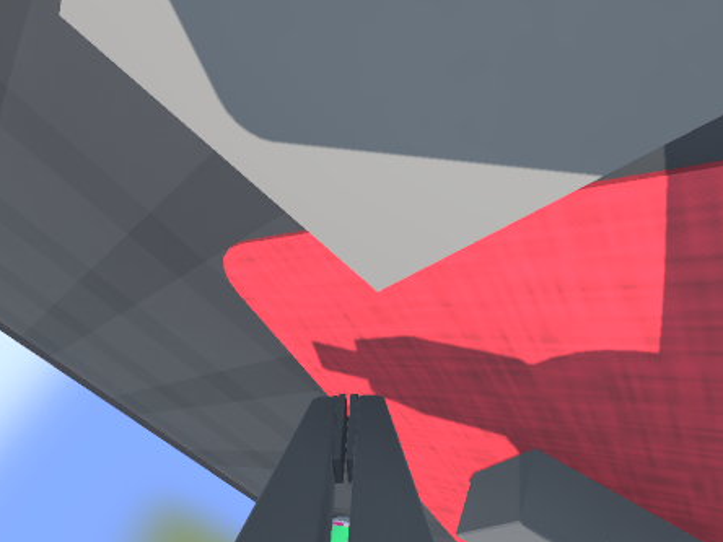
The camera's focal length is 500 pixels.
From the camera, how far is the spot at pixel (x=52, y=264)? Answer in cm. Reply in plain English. Approximately 18.6 cm.
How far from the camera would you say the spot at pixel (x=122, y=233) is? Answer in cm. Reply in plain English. Roughly 14.7 cm from the viewpoint.
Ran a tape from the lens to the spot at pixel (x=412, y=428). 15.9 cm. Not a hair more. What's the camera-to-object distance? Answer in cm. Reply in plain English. It's 15.9 cm away.
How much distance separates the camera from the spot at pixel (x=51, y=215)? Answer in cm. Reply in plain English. The camera is 15.7 cm from the spot at pixel (x=51, y=215).
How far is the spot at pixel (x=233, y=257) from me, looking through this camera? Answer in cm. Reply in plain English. 12.9 cm.
